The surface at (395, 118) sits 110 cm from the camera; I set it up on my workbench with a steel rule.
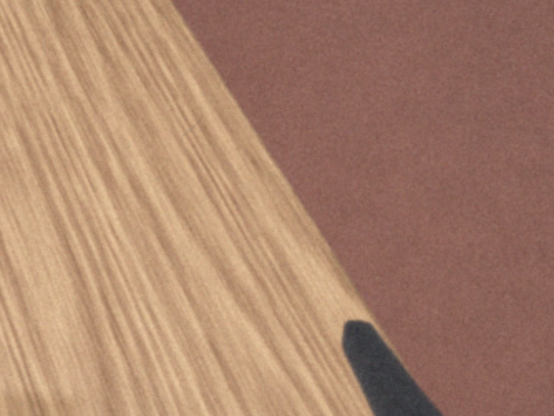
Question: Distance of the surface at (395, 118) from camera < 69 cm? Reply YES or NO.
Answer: NO

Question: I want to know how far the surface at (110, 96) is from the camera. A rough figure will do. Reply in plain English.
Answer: In camera coordinates, the surface at (110, 96) has a depth of 28 cm.

